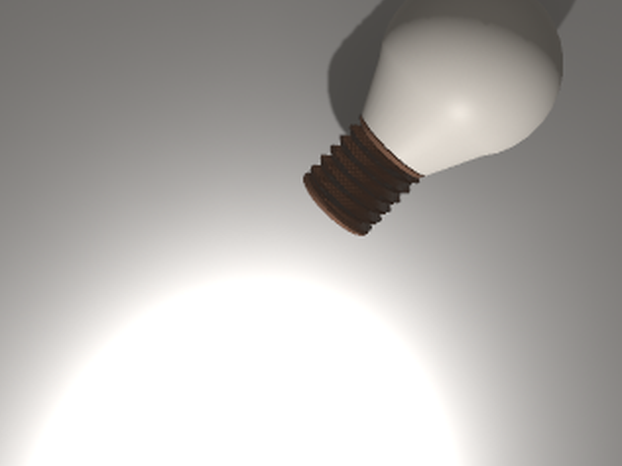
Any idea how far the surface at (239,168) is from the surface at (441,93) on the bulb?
8.6 centimetres

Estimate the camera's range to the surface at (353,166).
31.5 centimetres

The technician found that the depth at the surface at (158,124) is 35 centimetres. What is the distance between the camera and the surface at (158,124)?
35 centimetres

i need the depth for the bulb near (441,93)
29 centimetres

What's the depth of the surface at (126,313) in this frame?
37.2 centimetres

